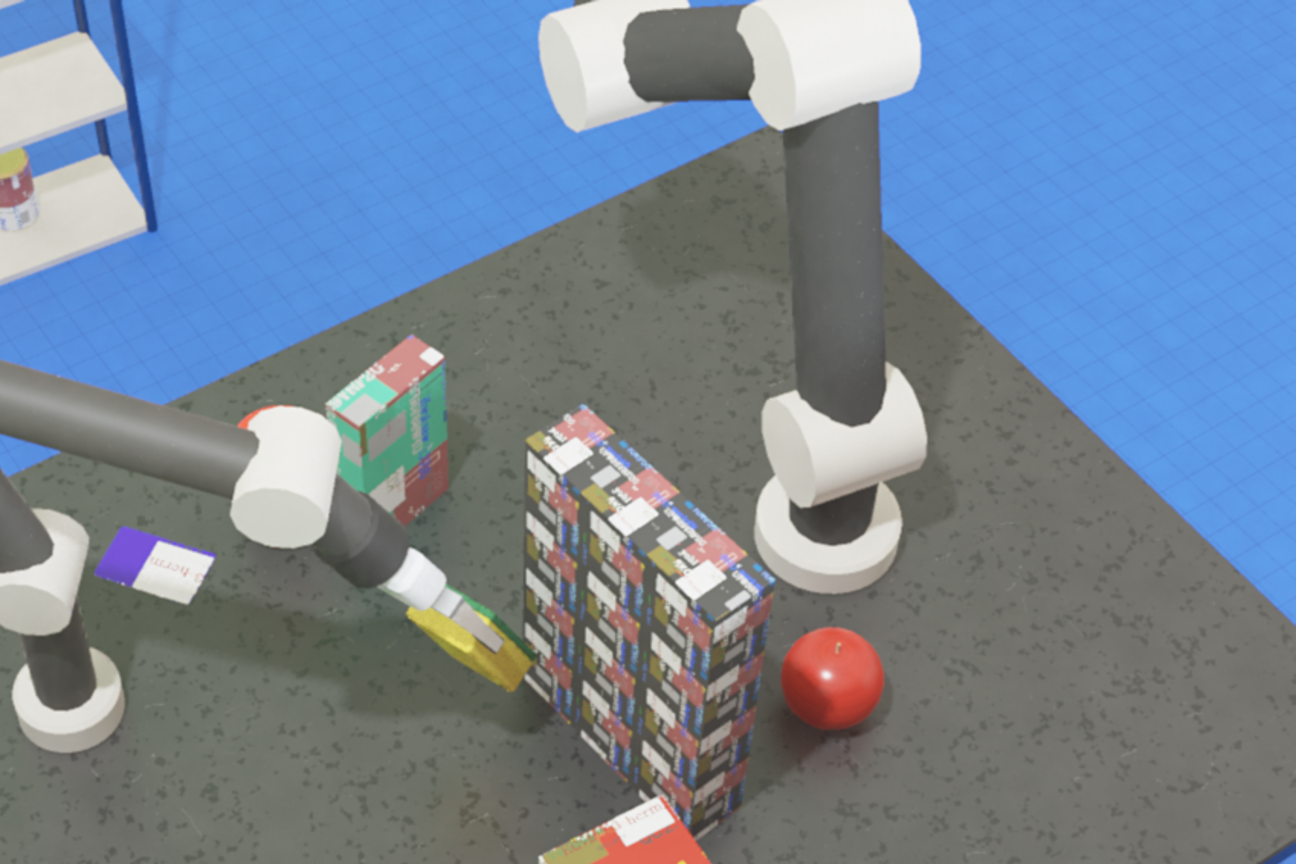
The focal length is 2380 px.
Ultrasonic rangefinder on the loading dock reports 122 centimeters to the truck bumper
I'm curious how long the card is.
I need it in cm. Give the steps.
Depth ≈ 196.4 cm
Edge pixels: (109, 551), (201, 579)
Size in pixels = √((201 - 109)² + (579 - 551)²) = 96 px
Real size = depth · size in pixels / focal length = 196.4 · 96 / 2380 = 7.9 cm
